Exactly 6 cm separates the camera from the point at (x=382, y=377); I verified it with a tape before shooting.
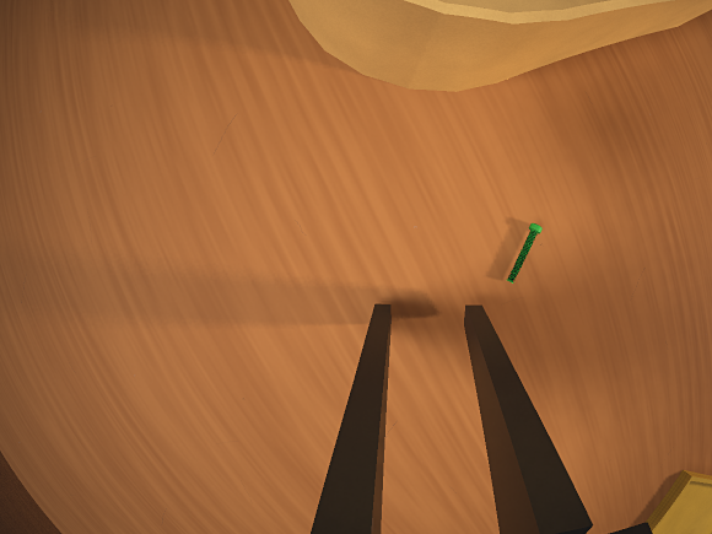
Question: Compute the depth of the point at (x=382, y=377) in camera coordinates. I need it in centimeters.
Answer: 6 cm

